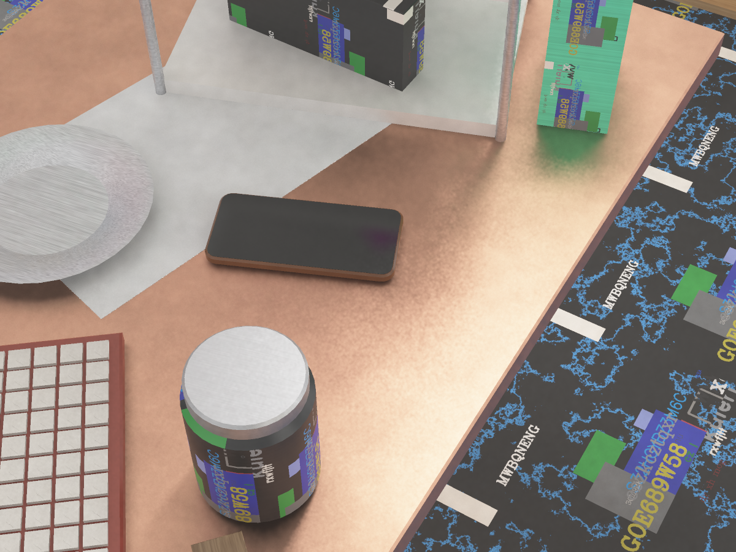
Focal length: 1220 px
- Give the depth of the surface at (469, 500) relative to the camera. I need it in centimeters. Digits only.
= 165.4
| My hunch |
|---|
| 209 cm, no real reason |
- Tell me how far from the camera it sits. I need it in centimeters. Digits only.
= 165.4
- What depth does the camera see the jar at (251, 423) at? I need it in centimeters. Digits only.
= 74
